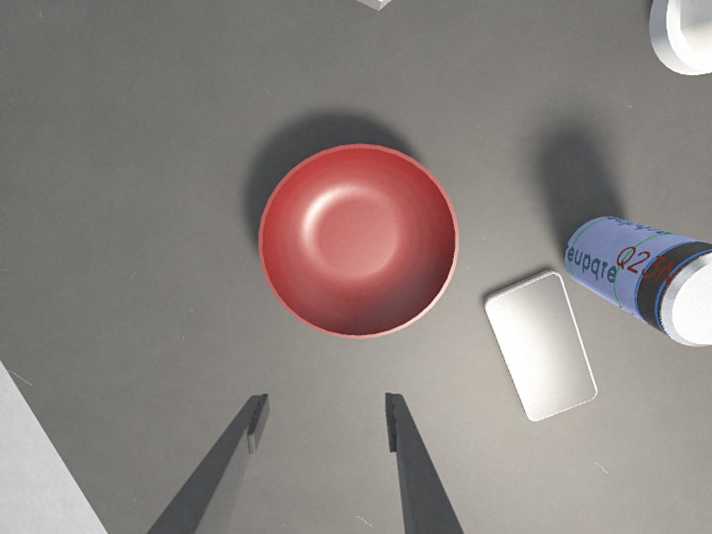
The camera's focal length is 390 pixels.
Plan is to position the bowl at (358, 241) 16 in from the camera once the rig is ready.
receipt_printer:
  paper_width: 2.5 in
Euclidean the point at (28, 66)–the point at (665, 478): 29 in
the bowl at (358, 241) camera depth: 14 in
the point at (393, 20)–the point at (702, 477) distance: 23 in
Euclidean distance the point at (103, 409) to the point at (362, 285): 12 in
